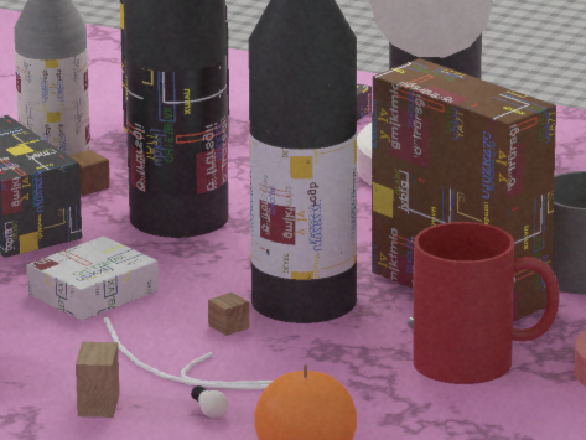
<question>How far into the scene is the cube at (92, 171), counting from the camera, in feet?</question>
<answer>9.9 ft.</answer>
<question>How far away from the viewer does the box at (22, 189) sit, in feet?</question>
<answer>9.4 ft.</answer>
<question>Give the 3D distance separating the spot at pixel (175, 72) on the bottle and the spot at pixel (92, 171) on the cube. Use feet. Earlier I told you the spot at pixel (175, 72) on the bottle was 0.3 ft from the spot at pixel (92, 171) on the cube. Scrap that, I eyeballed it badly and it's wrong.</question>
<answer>0.6 ft.</answer>
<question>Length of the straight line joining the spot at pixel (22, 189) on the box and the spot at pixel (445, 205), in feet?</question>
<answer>1.2 ft.</answer>
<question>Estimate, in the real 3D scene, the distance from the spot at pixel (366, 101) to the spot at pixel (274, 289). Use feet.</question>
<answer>1.5 ft.</answer>
